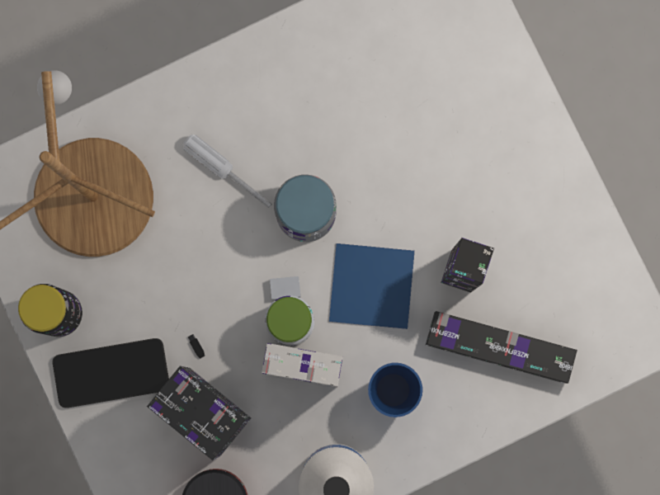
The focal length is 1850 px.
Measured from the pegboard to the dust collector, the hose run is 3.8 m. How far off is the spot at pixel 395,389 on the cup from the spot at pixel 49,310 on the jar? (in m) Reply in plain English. Estimated: 0.46 m.
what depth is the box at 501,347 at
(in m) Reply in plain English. 2.37 m or so.
